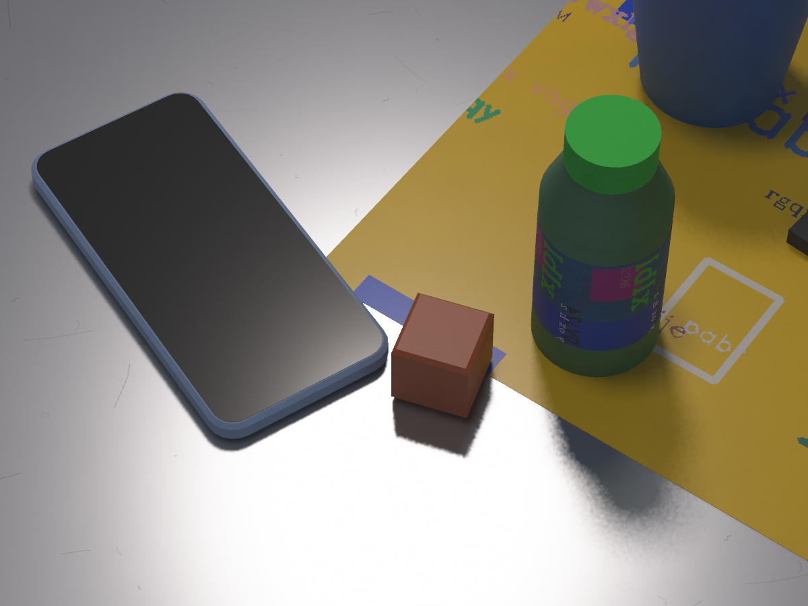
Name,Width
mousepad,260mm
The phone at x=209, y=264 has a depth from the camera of 933mm.
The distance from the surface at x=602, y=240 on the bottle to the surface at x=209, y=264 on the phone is 149mm.
